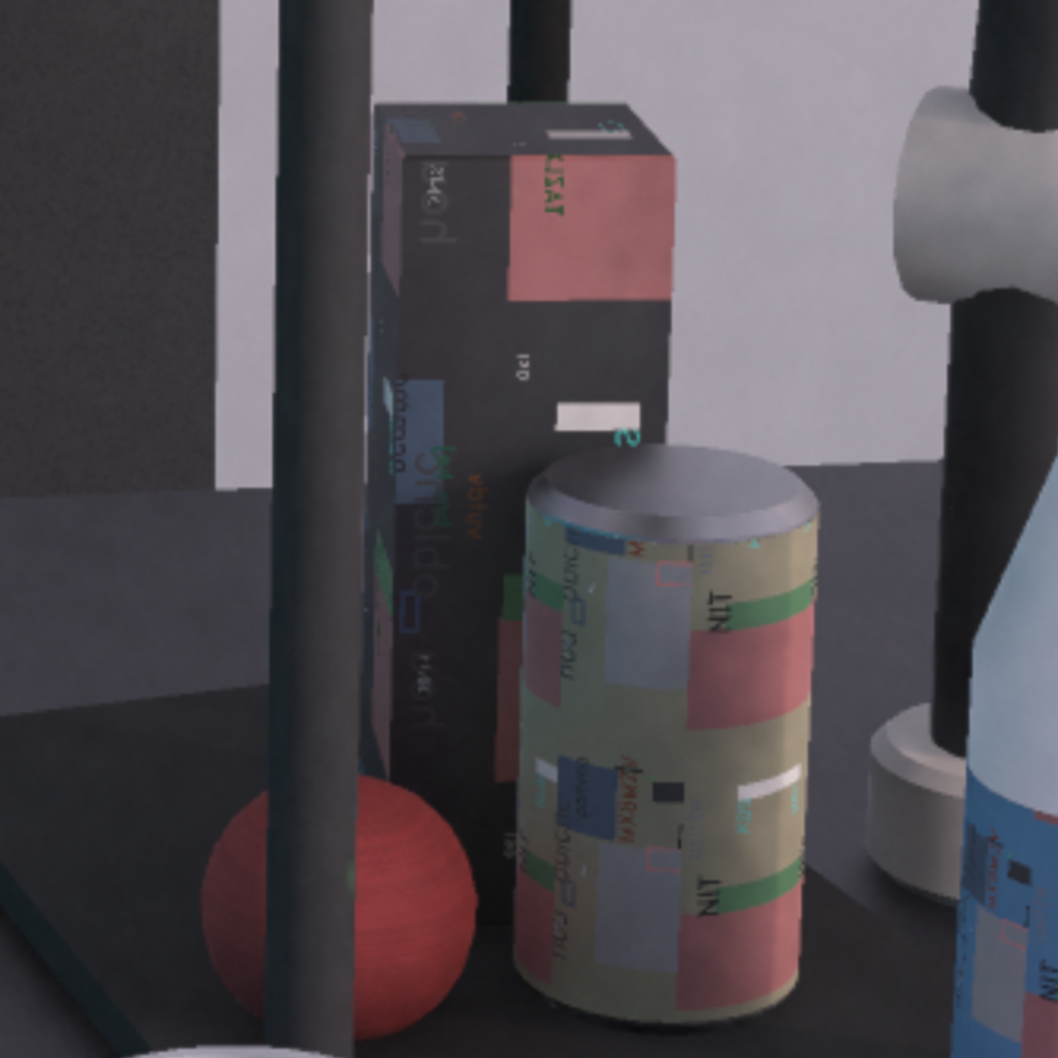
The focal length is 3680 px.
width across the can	64 millimeters
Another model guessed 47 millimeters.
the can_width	64 millimeters
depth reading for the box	867 millimeters
